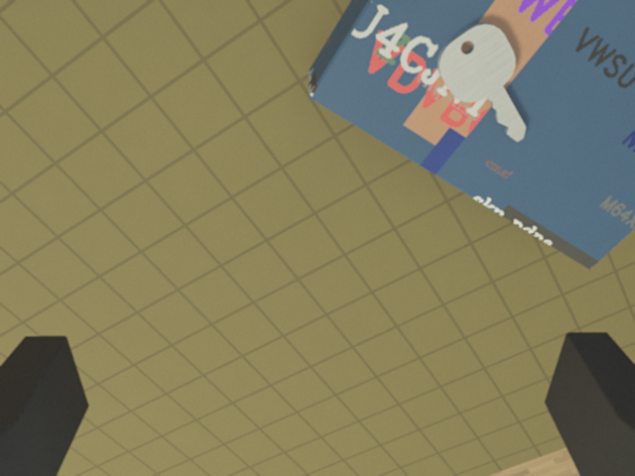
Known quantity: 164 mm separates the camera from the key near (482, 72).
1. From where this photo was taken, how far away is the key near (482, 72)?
164 mm
